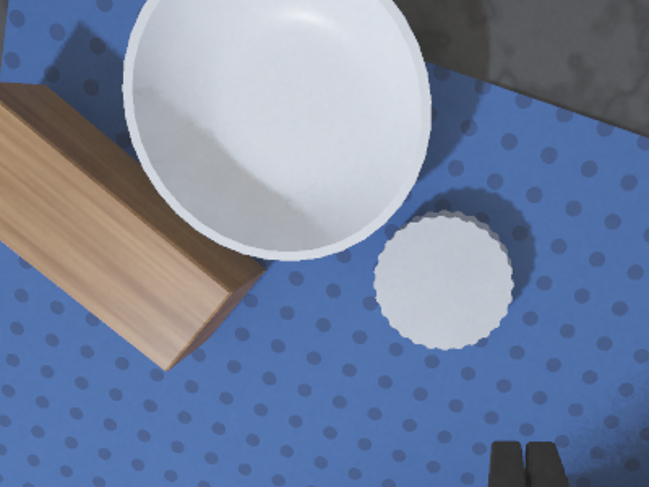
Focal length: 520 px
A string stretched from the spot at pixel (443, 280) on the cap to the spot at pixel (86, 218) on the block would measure 12 centimetres.
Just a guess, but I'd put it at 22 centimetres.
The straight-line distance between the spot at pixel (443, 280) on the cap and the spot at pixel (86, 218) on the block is 12 centimetres.
